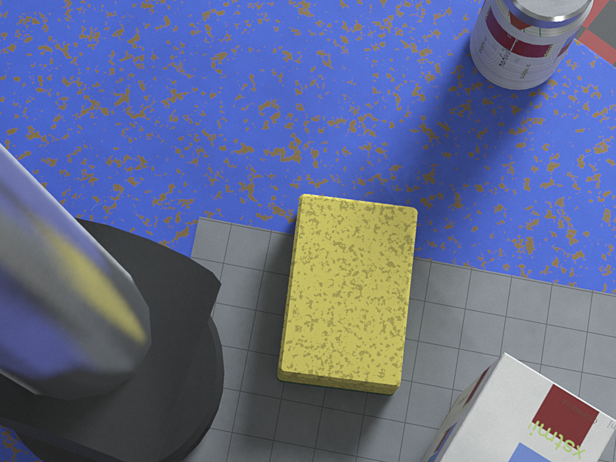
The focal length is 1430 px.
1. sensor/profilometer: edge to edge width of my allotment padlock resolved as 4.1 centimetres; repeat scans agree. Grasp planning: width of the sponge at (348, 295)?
Around 7.4 centimetres
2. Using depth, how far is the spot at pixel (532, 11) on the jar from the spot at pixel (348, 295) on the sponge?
Around 20.2 centimetres
